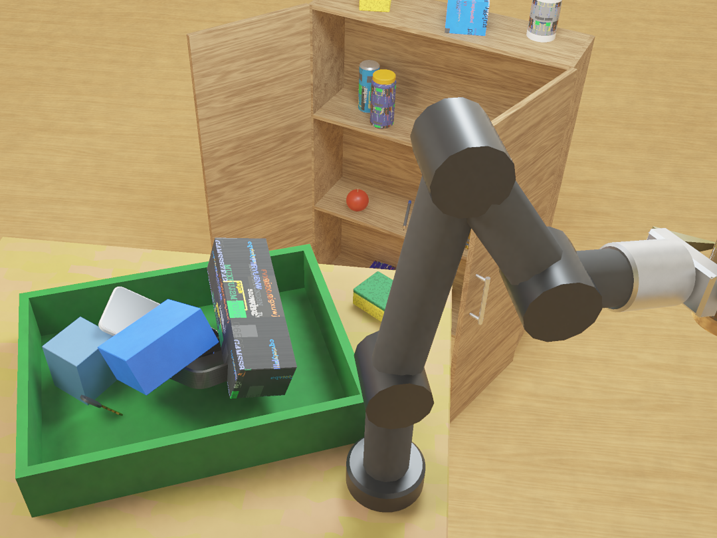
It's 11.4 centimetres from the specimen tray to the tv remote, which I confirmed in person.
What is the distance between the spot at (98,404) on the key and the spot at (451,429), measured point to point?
132.6 centimetres.

